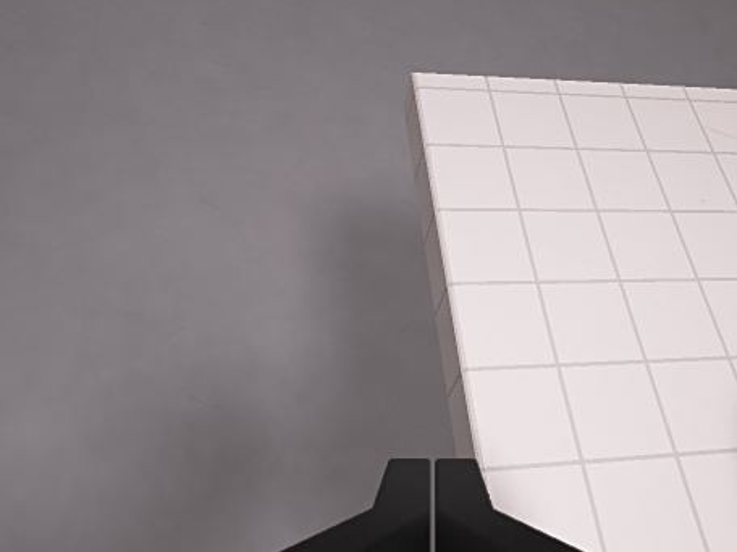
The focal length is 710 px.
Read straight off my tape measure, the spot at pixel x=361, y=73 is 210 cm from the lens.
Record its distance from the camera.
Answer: 210 cm
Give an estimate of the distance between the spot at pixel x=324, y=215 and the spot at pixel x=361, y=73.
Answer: 54.7 cm
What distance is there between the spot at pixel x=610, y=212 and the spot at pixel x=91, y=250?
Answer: 149.4 cm
